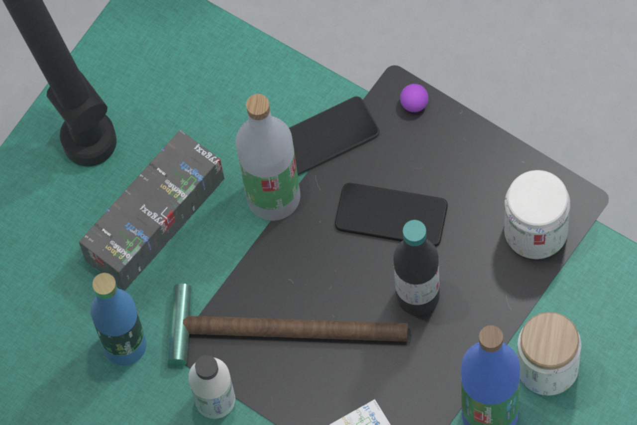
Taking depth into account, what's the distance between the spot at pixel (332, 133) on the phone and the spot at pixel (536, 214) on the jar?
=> About 0.35 m
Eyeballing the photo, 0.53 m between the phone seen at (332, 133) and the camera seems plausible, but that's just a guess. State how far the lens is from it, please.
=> About 3.87 m
